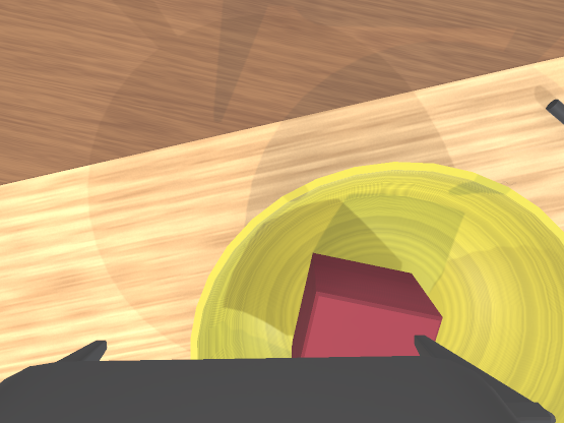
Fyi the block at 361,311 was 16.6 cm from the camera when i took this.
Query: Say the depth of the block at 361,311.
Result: 16.6 cm.
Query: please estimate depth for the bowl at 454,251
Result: Roughly 20.9 cm.
